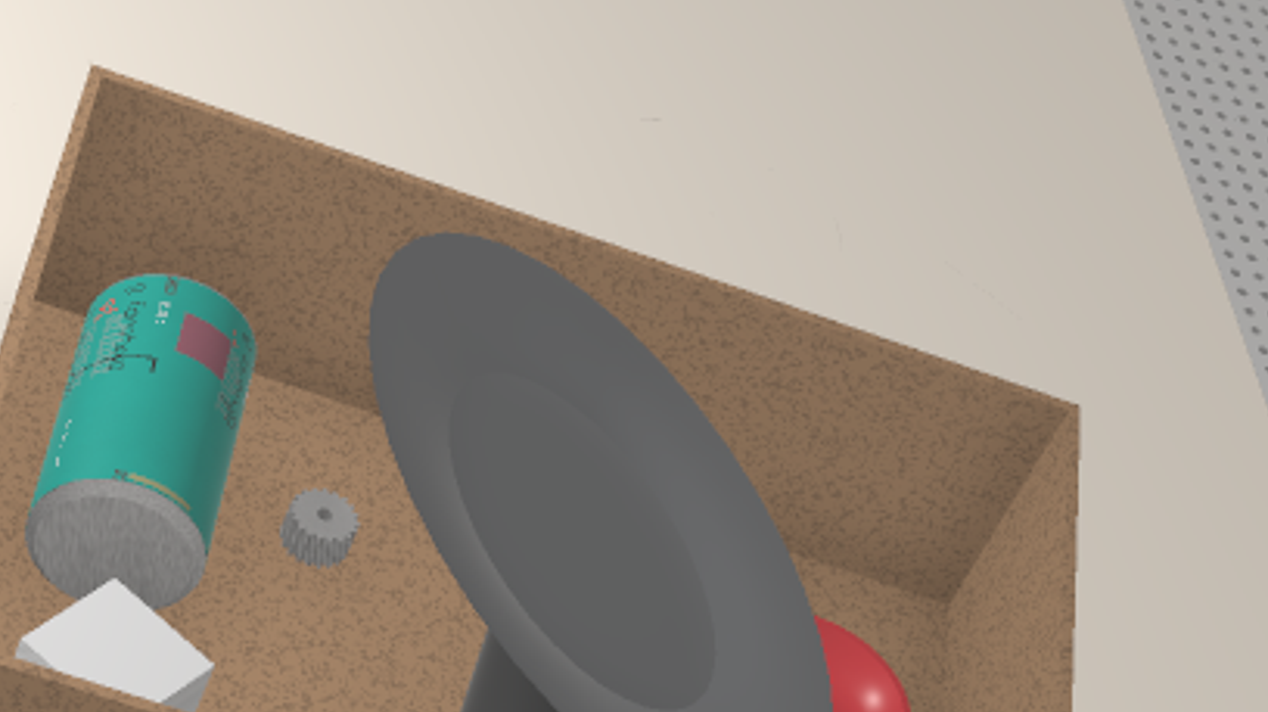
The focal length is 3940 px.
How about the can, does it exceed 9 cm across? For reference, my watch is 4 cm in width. No
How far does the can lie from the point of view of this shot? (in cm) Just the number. 142
